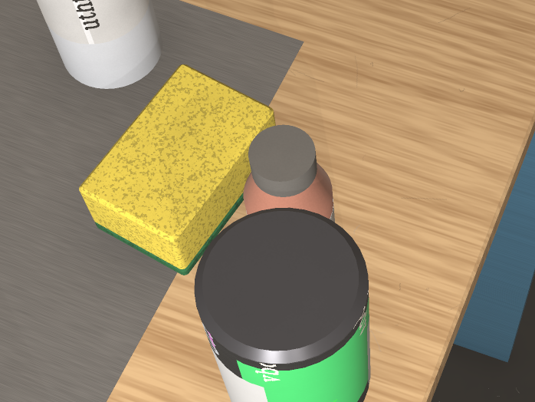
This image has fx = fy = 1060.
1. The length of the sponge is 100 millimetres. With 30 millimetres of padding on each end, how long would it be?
160 millimetres
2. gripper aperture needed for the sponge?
about 69 millimetres
